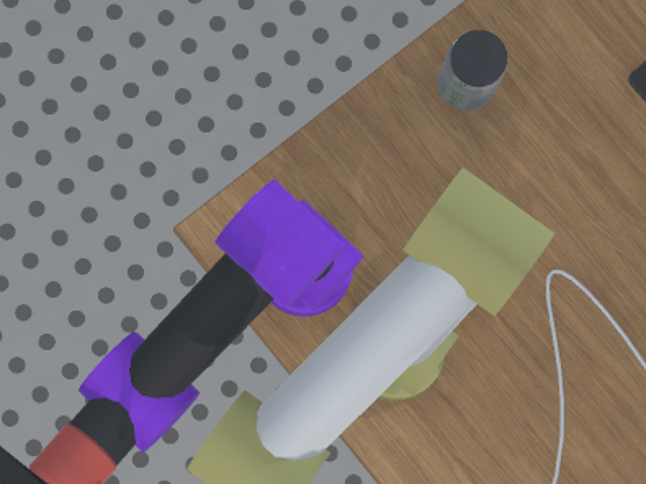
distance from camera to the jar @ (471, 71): 7.8 feet
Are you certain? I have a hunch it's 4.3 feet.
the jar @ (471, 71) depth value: 7.8 feet
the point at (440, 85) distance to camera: 8.1 feet
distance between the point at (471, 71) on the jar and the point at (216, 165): 3.4 feet
